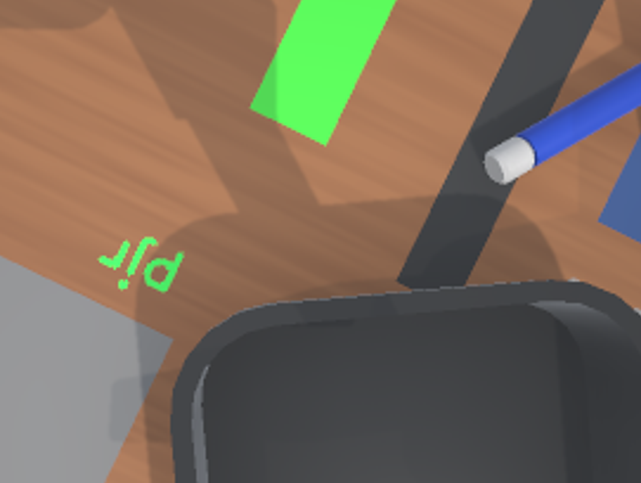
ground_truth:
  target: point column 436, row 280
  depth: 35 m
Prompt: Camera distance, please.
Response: 35 m can't be right. It looks like about 0.15 m.

